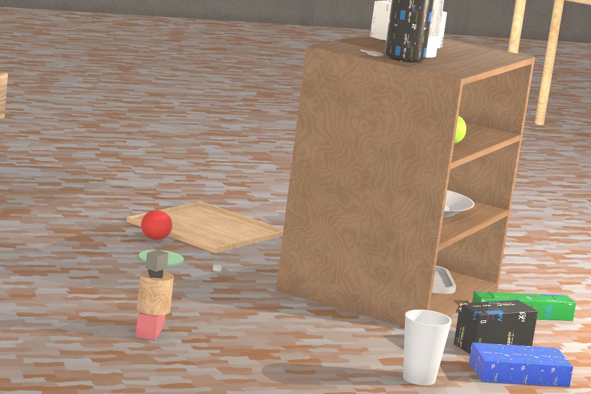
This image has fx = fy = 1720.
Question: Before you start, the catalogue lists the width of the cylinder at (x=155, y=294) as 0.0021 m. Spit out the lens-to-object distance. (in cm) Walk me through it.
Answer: 0.0021 m can't be right, so I'll go by the picture.
Real size ~ 5.6 cm
Edges: (138, 291), (171, 294)
Size in pixels = sqrt((171 - 138)**2 + (294 - 291)**2) = 33 px
Distance = focal length * real size / size in pixels = 1720 * 5.6 / 33 = 291.9 cm
